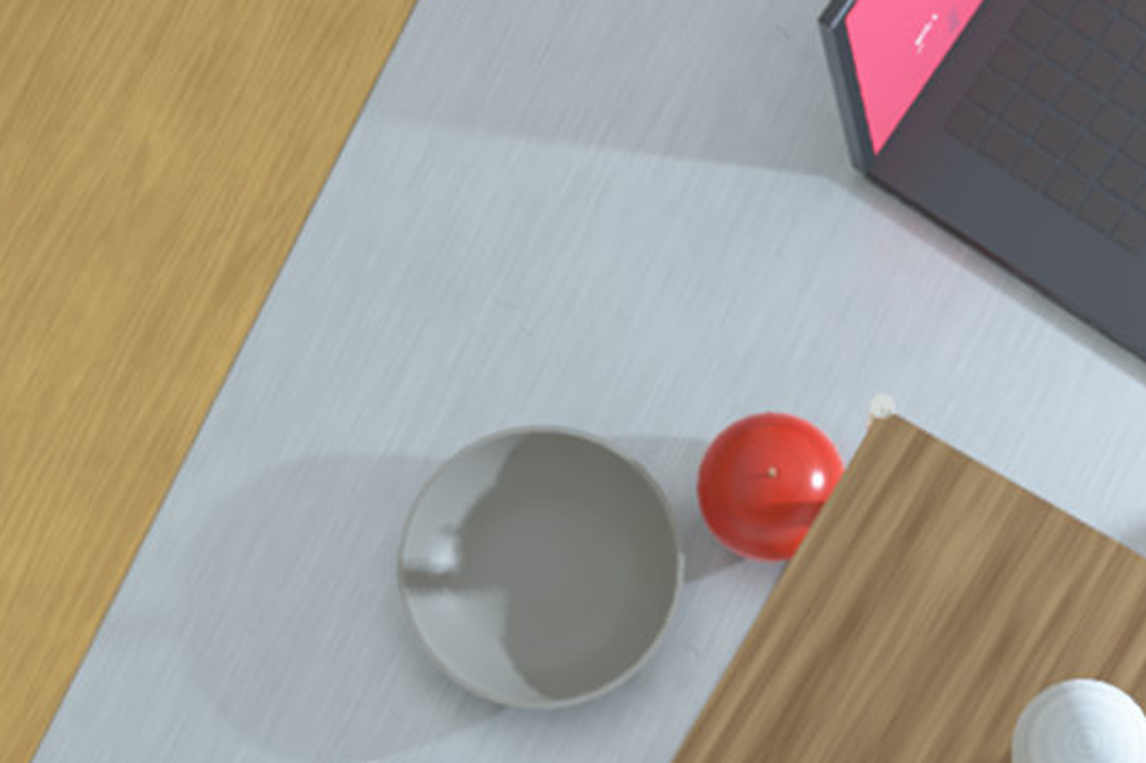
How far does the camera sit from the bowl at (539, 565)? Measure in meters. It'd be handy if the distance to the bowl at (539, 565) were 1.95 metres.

The depth of the bowl at (539, 565) is 2.2 metres.

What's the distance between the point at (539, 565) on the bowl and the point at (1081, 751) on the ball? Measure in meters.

The 3D distance between the point at (539, 565) on the bowl and the point at (1081, 751) on the ball comes to 0.44 metres.

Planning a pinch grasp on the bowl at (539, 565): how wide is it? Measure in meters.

Width-wise, the bowl at (539, 565) comes in at 0.13 metres.

